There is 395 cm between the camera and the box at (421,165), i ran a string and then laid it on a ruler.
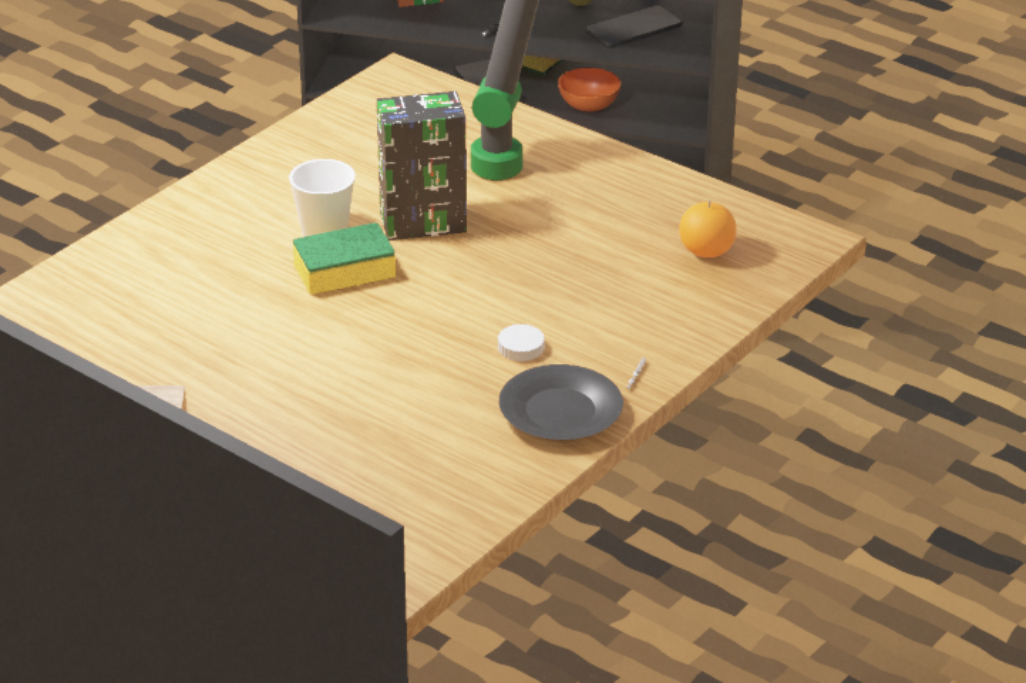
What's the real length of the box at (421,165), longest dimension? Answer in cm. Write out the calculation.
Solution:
Depth ≈ 395.0 cm (as stated)
Endpoints: (420, 93), (425, 236)
Apparent size = √((425 − 420)² + (236 − 93)²) = 143 px
Focal length ≈ 2410 px
Actual size = depth × apparent size ÷ focal length = 395.0 × 143 ÷ 2410 = 23.4 cm
